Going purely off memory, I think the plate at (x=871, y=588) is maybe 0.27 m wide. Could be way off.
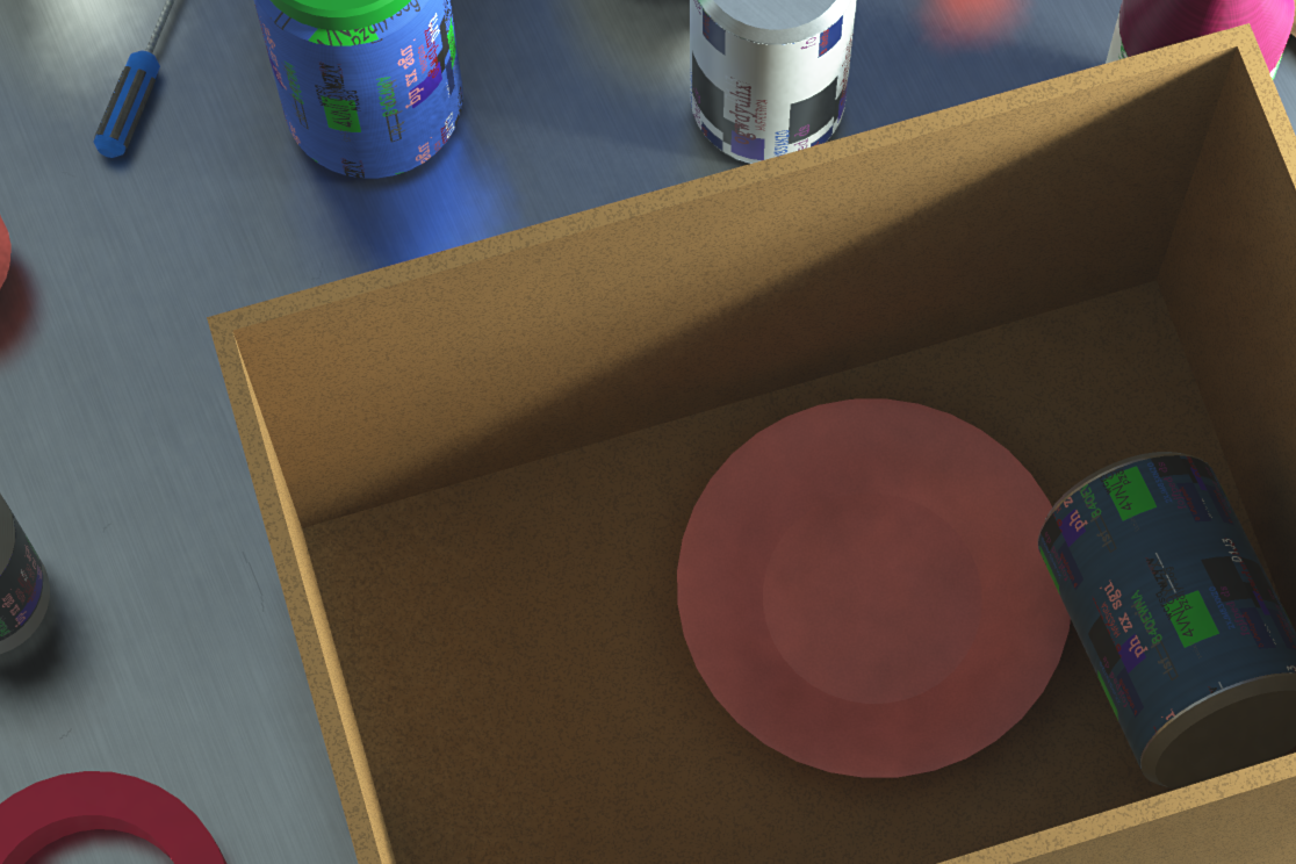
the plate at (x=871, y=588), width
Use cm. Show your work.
Distance from the camera ~ 130.6 cm
Opposite edges: (680, 620), (1043, 560)
Size in the image = sqrt((1043 - 680)**2 + (620 - 560)**2) = 368 px
Focal length ~ 3320 px
Actual size = distance from the camera * size in the image / focal length = 130.6 * 368 / 3320 = 14.5 cm
